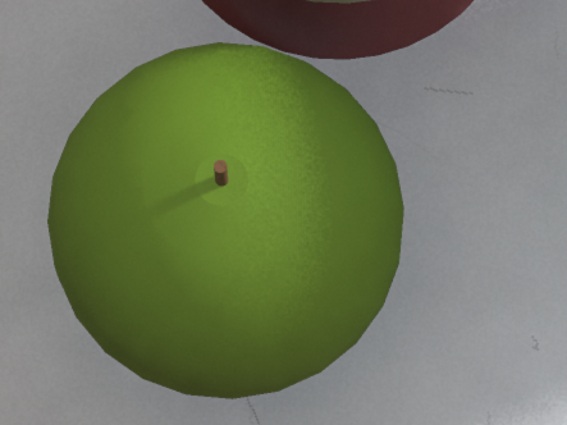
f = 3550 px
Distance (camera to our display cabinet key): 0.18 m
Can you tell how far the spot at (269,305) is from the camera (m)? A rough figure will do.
0.67 m

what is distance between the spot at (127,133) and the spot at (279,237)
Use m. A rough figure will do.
0.04 m

